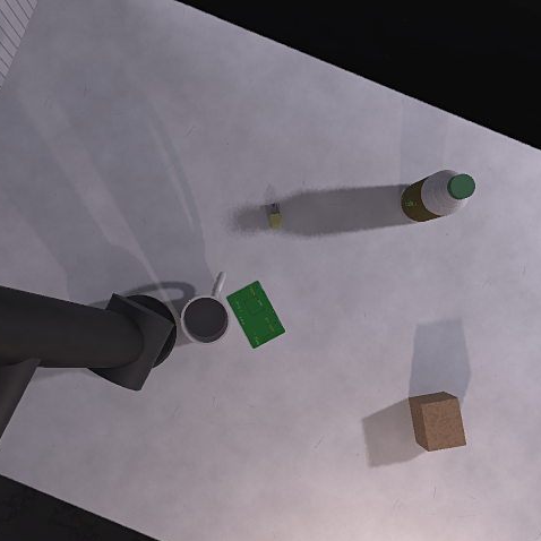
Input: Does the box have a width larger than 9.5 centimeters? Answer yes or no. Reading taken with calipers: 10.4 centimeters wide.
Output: yes
